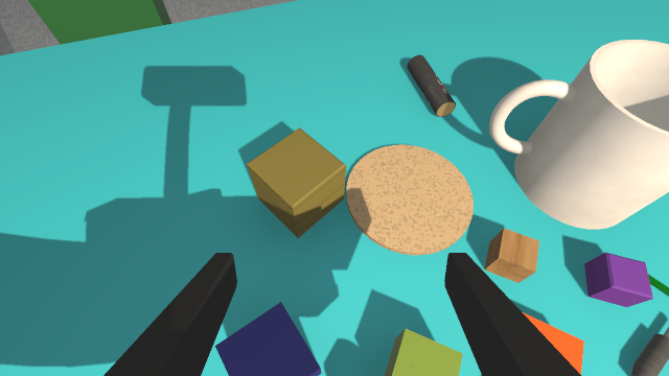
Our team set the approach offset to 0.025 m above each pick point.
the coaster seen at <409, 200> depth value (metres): 0.247
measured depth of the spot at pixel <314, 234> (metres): 0.235
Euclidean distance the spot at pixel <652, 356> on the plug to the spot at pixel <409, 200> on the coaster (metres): 0.161
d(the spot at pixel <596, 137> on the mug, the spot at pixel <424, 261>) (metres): 0.123
